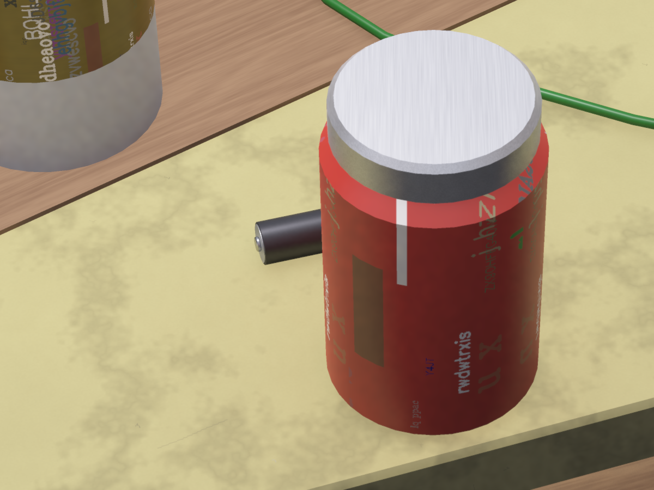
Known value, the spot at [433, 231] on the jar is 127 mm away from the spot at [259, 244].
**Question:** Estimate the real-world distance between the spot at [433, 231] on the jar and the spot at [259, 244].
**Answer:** 127 mm.

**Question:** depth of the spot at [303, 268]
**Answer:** Around 827 mm.

